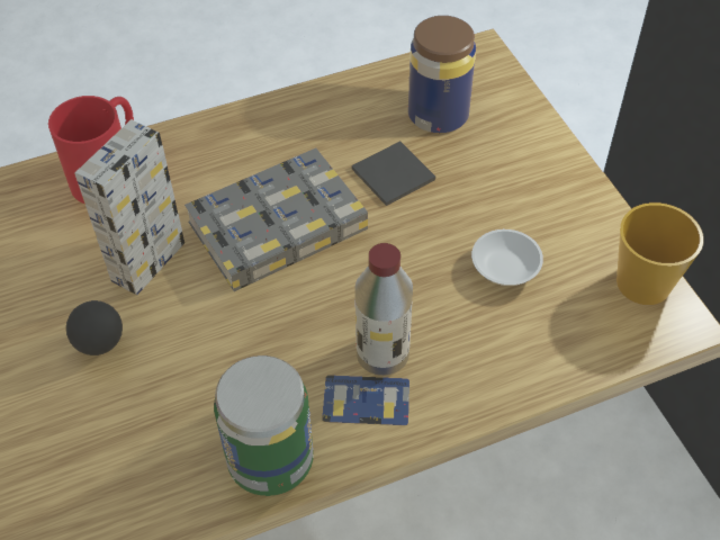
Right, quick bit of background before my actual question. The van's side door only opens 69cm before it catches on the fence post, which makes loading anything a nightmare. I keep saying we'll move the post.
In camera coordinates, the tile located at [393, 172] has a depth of 120.6cm.
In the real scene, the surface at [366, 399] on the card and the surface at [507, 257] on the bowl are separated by 24cm, point to point.
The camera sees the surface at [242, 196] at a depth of 115.3cm.
